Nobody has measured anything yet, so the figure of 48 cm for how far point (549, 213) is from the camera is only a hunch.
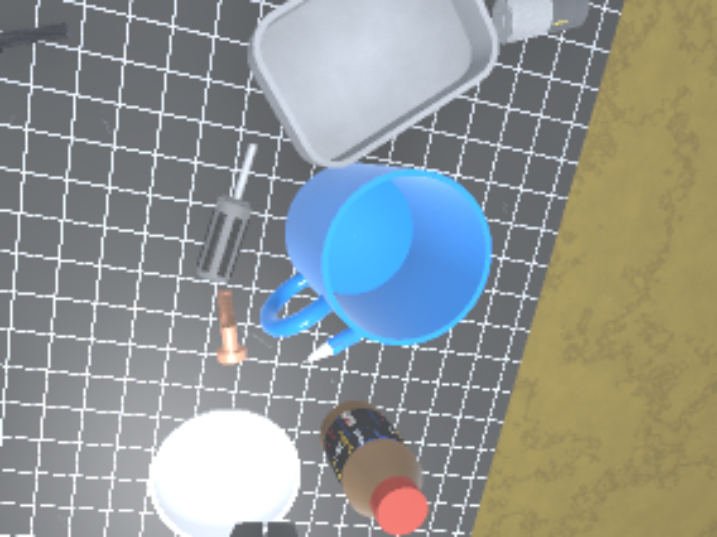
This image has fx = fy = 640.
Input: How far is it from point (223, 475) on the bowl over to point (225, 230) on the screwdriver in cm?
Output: 17.1 cm
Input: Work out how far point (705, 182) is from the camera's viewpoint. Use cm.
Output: 135 cm
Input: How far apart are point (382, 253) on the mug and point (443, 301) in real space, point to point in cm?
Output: 8.2 cm
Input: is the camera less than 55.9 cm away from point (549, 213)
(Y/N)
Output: Y
